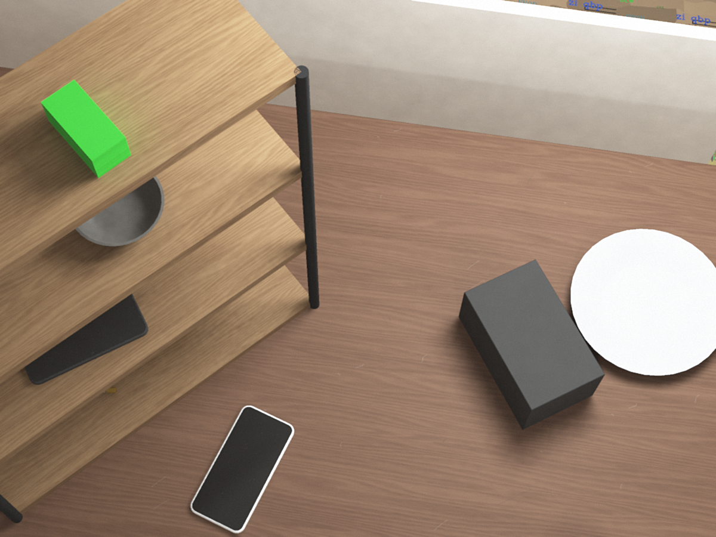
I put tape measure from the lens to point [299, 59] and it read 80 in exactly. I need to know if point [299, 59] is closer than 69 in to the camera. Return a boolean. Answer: false
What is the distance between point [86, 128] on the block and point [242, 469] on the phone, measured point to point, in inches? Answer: 26 in
